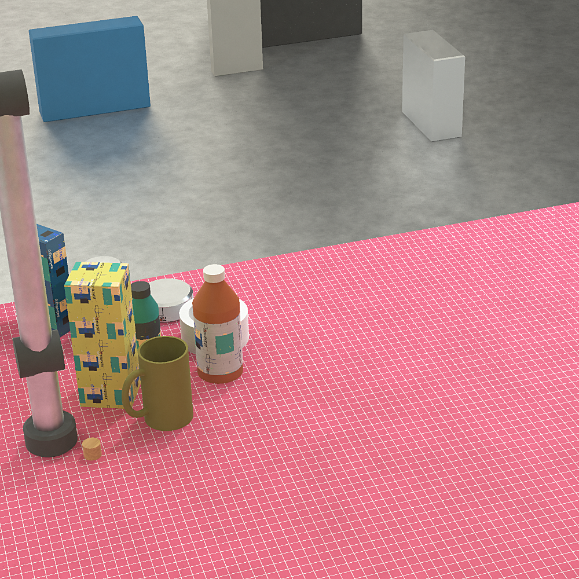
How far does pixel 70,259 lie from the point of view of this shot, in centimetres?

352

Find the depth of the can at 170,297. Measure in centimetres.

207

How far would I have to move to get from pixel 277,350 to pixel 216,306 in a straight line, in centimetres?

17

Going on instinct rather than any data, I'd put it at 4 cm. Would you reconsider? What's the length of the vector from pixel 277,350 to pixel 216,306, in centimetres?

17

